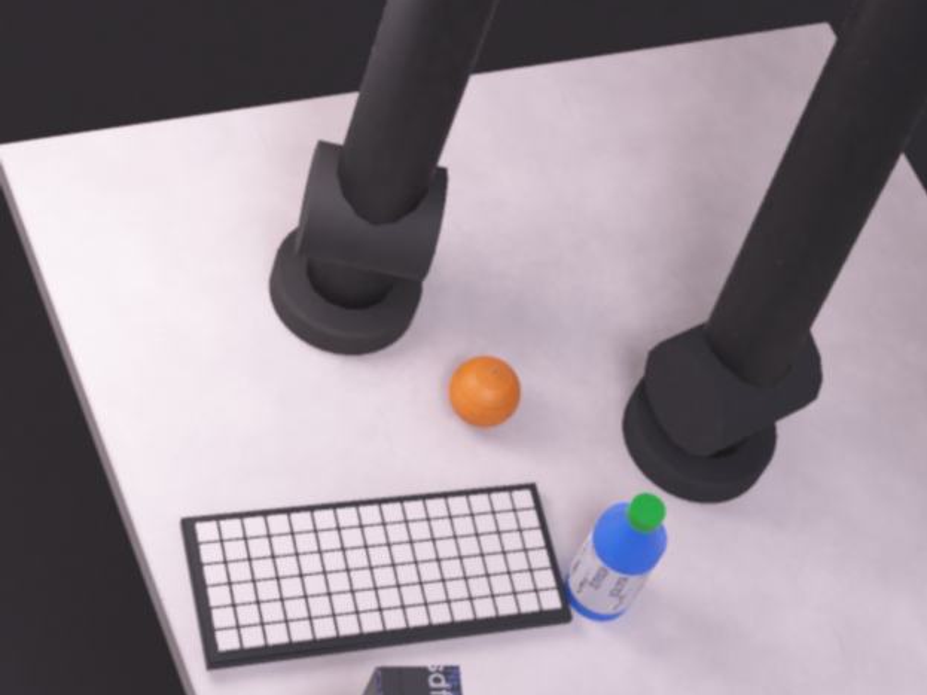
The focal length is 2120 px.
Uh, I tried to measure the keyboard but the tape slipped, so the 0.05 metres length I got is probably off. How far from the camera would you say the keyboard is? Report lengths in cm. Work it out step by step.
Physical size ≈ 30.0 cm
Edges: (192, 594), (552, 547)
Apparent size = sqrt((552 - 192)^2 + (594 - 547)^2) = 363 px
Distance = focal length * physical size / apparent size = 2120 * 30.0 / 363 = 175.2 cm
